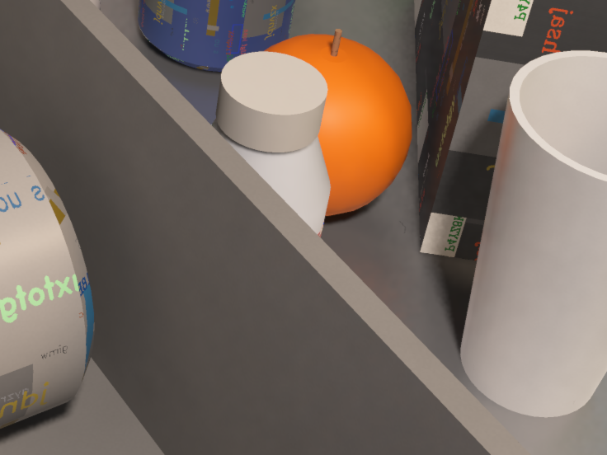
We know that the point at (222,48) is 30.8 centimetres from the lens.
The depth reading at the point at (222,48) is 30.8 centimetres.
